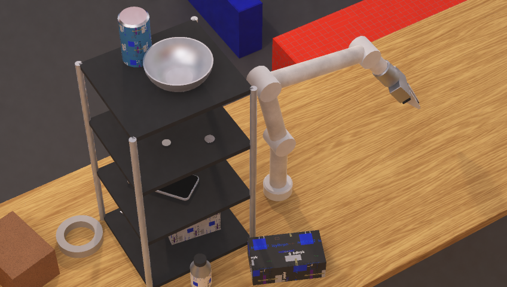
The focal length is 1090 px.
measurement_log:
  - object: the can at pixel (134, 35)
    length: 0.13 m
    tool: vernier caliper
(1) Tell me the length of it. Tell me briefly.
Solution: The span of the can at pixel (134, 35) along its longest direction is 0.13 m.
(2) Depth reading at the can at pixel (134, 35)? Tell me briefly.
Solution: The can at pixel (134, 35) is at a depth of 2.22 m.
